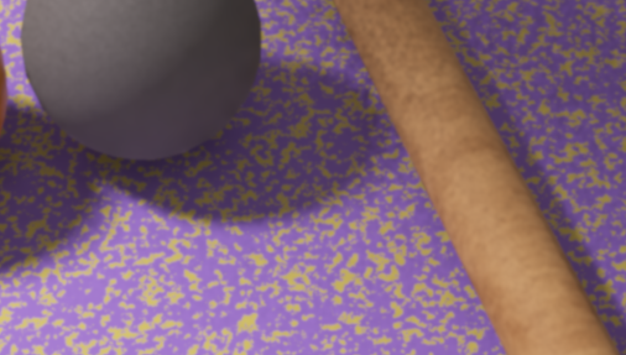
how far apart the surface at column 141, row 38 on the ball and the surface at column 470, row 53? Around 12 cm
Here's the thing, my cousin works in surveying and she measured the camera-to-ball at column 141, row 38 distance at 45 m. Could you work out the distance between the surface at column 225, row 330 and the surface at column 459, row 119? Around 9 cm
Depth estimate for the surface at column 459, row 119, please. Around 47 cm
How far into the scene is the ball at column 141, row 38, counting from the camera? That 45 m doesn't fit this picture. I'd estimate 45 cm.
